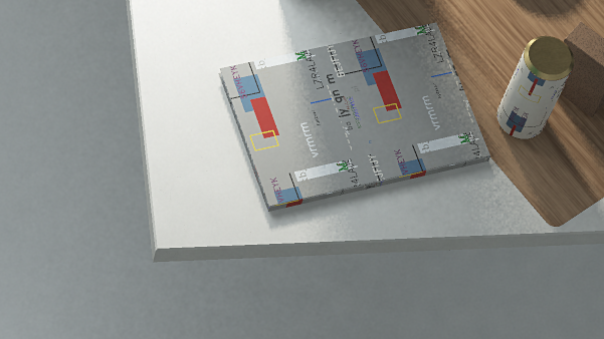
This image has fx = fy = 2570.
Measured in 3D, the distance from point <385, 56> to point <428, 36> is 0.06 meters.
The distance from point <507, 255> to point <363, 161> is 0.89 meters.
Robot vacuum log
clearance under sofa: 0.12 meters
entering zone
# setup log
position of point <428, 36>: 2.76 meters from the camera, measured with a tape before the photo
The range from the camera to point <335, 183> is 2.66 meters.
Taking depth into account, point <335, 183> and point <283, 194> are 0.06 meters apart.
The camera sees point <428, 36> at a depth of 2.76 meters.
